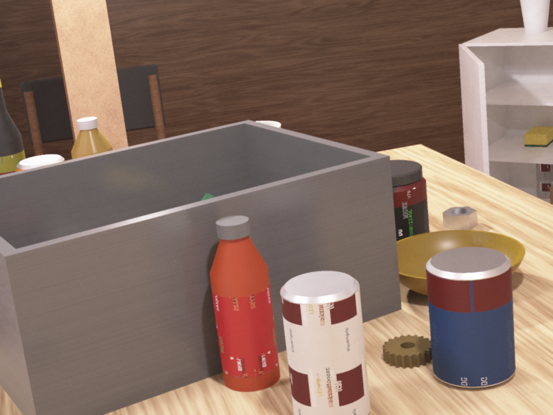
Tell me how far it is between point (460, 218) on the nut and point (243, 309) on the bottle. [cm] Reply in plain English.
The vector from point (460, 218) on the nut to point (243, 309) on the bottle has a length of 47.6 centimetres.
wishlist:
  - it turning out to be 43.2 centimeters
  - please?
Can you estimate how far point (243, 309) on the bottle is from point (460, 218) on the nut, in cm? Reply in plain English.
Taking depth into account, point (460, 218) on the nut and point (243, 309) on the bottle are 47.6 centimetres apart.
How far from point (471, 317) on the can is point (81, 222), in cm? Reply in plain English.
As the crow flies, point (471, 317) on the can to point (81, 222) is 51 centimetres.
